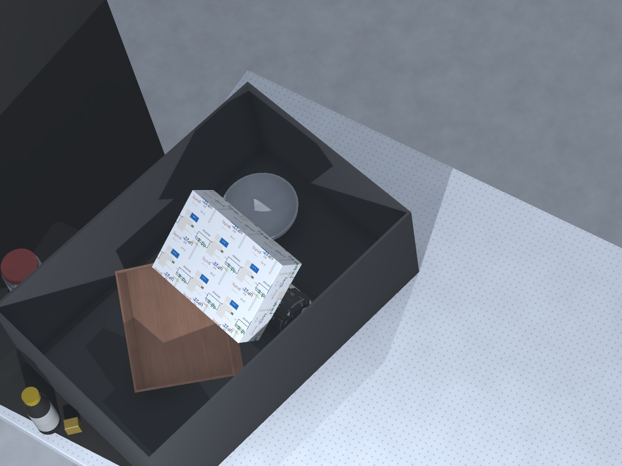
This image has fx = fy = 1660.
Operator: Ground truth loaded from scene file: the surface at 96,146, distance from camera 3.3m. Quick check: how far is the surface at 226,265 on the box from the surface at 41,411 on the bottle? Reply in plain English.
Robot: 0.38m
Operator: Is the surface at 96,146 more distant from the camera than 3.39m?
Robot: no
